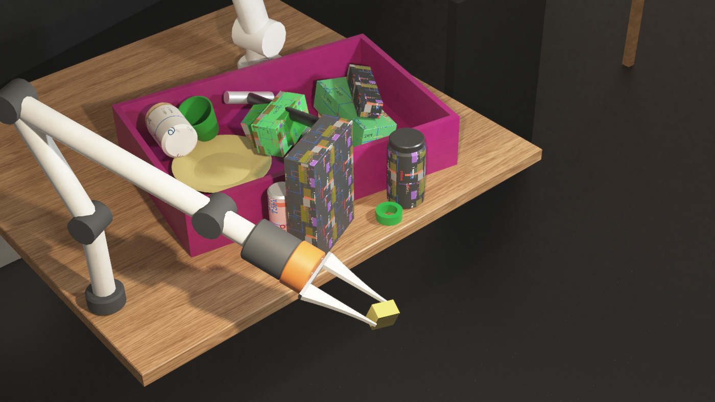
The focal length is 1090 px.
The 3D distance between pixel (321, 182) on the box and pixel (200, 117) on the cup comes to 0.5 meters.
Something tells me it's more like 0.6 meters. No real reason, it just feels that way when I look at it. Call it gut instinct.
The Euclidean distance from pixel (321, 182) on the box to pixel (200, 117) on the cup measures 0.5 meters.
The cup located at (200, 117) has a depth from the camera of 2.3 meters.
